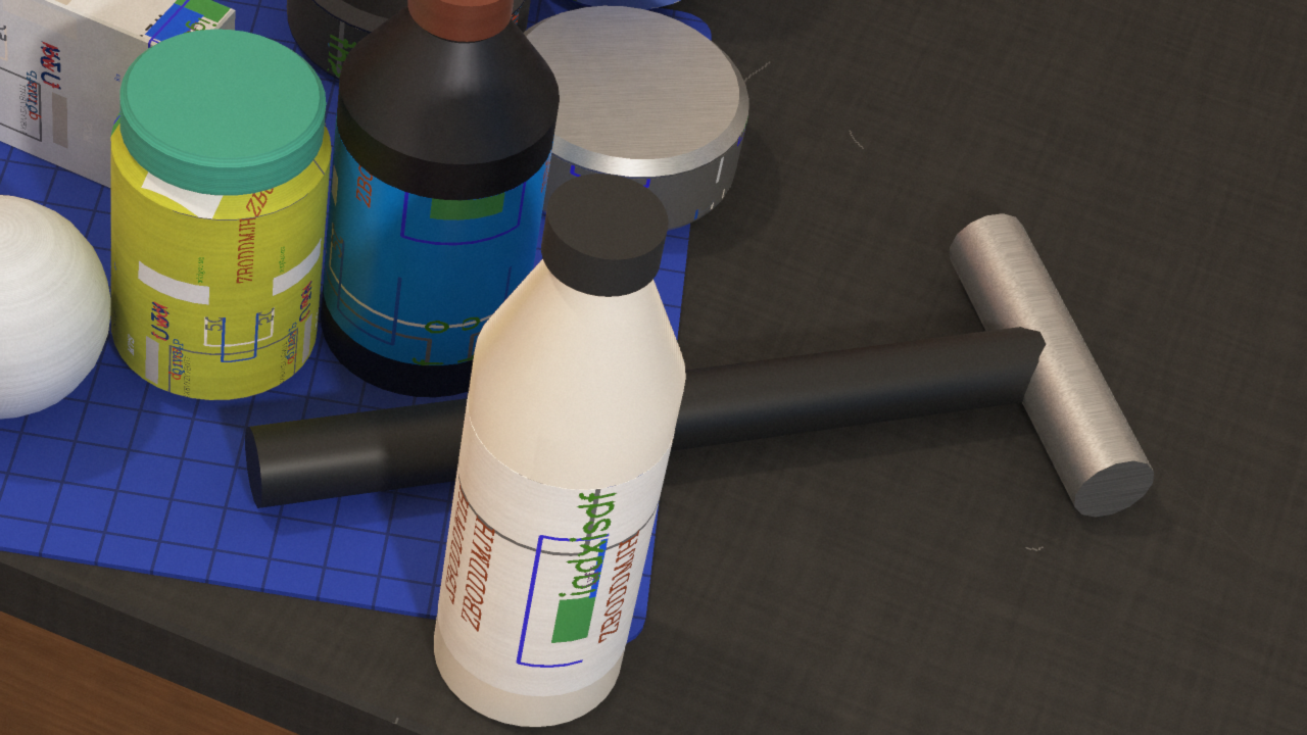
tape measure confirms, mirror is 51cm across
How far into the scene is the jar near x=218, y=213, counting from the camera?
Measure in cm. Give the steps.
Real size ≈ 11.4 cm
Opposite edges: (221, 30), (221, 399)
Apparent size = 399 − 30 = 369 px
Focal length ≈ 2740 px
Distance = focal length × real size ÷ apparent size = 2740 × 11.4 ÷ 369 = 84.7 cm
